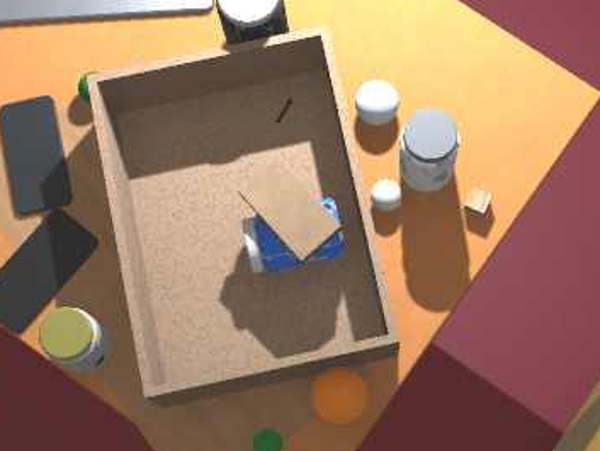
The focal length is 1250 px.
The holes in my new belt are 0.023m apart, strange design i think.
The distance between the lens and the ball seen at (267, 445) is 1.5m.
